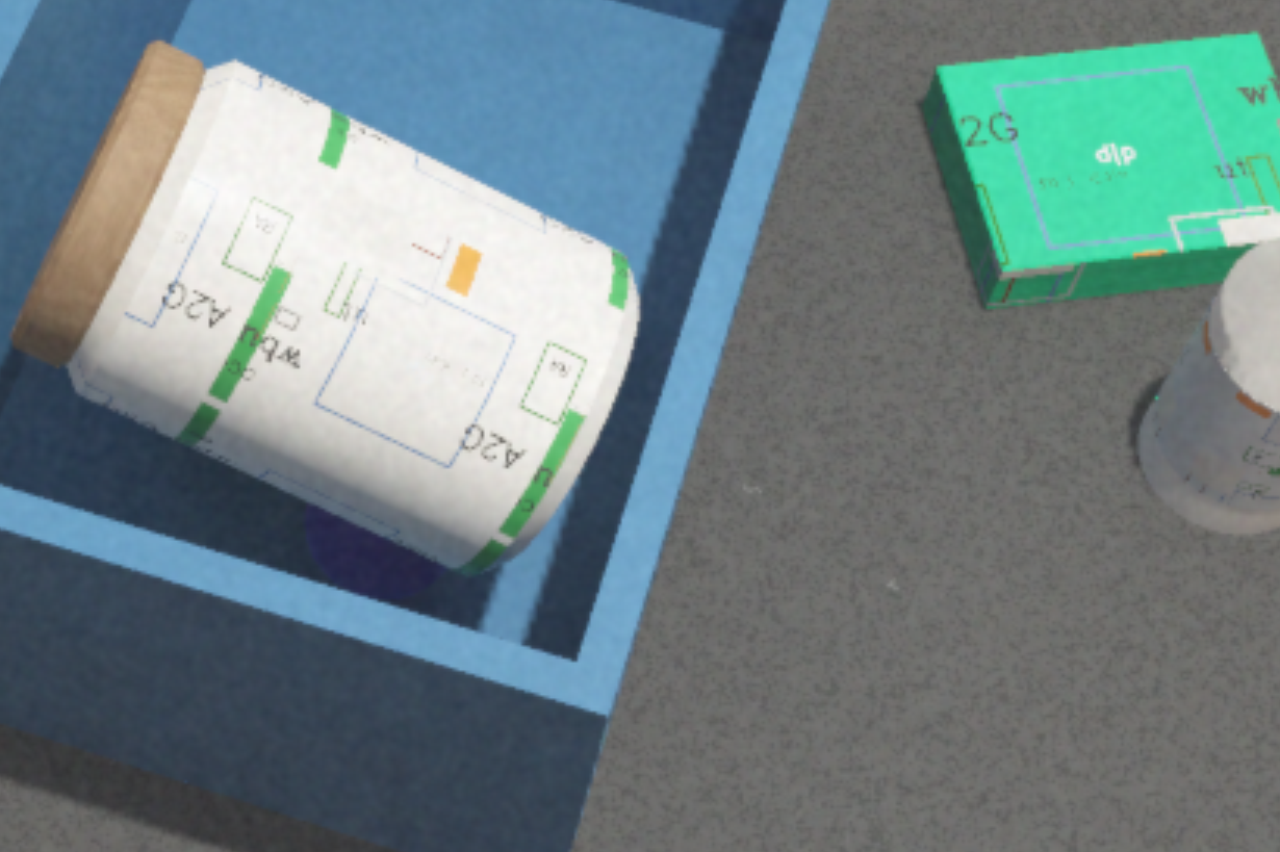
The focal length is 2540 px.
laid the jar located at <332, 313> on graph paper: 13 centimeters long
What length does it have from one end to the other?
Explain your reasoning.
Actual size = 13.0 cm (as stated)
So the length is 13.0 cm.
